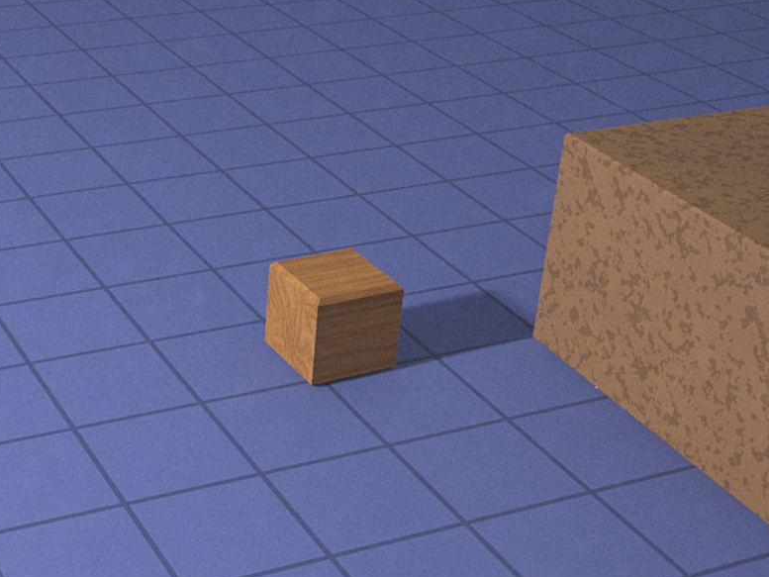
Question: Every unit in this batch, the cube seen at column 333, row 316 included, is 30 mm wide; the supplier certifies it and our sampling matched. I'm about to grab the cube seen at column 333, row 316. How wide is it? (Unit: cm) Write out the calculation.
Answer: Real size ≈ 3.0 cm (as stated)
So the width is 3.0 cm.
